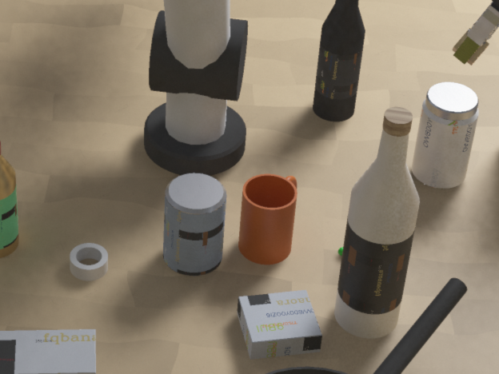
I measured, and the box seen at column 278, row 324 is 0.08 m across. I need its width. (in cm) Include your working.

Real span ≈ 8.0 cm, as given
So the width is 8.0 cm.
